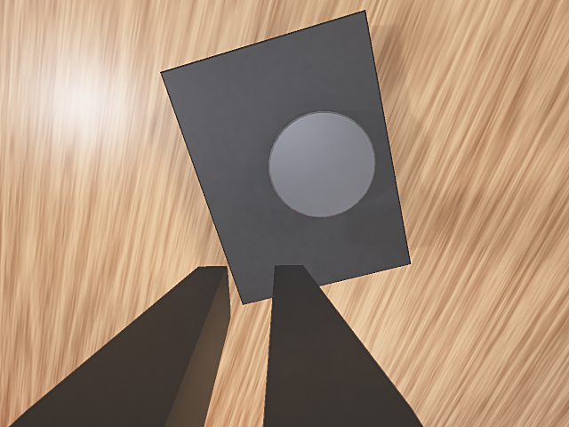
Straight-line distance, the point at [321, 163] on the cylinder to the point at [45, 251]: 17.8 centimetres.
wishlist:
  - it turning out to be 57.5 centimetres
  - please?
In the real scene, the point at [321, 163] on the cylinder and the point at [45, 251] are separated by 17.8 centimetres, point to point.
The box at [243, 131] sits 15.1 centimetres from the camera.
